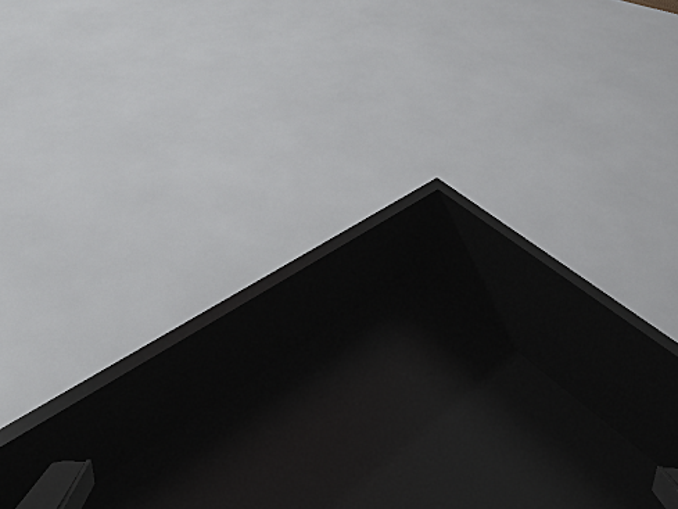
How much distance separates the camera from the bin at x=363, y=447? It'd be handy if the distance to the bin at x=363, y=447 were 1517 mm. About 271 mm from the camera.
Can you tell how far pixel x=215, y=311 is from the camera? The camera is 242 mm from pixel x=215, y=311.
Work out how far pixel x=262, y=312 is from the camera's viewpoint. I'd say 260 mm.
